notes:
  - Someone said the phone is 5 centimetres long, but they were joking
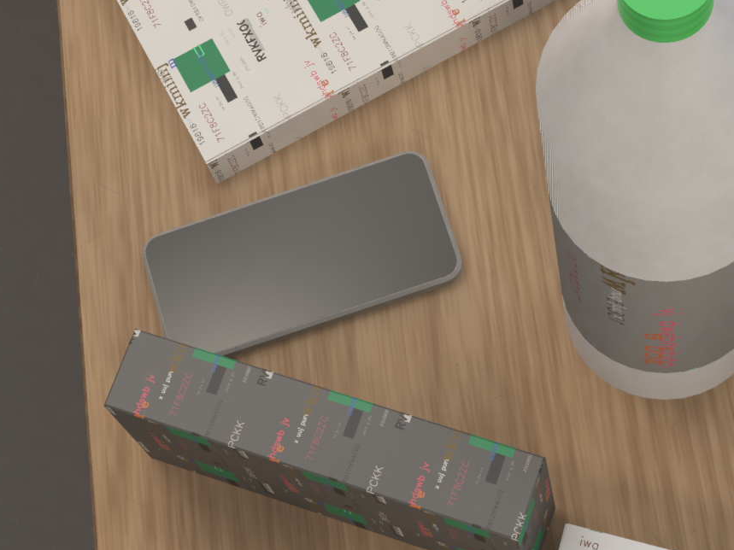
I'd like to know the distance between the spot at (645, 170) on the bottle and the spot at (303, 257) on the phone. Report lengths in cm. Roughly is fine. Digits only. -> 29
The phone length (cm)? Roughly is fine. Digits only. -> 14
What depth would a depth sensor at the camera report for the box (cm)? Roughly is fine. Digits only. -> 81
